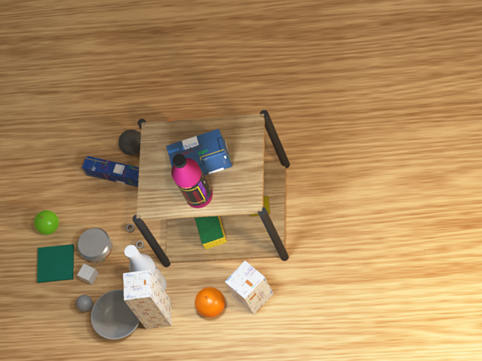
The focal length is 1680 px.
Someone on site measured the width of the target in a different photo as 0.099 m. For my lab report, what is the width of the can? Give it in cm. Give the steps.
Depth ≈ 420.3 cm
Edges: (81, 255), (108, 235)
Size in pixels = √((108 − 81)² + (255 − 235)²) = 34 px
Real size = depth × size in pixels / focal length = 420.3 × 34 / 1680 = 8.5 cm
